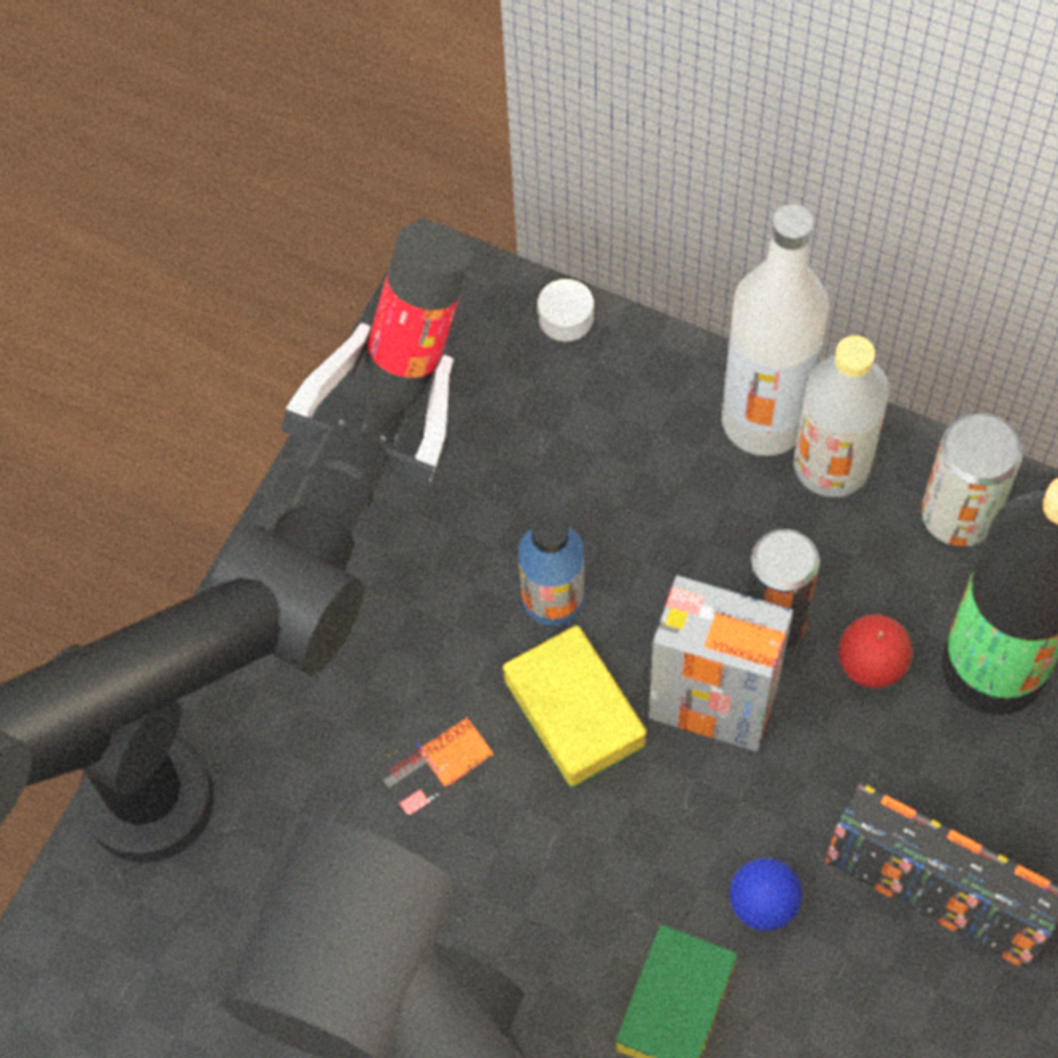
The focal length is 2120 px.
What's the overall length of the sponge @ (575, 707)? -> 0.12 meters.
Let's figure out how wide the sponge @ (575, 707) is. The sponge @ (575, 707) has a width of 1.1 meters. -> About 0.08 meters, going by the photo. Is 1.1 meters a typo?
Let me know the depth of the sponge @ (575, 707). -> 1.72 meters.
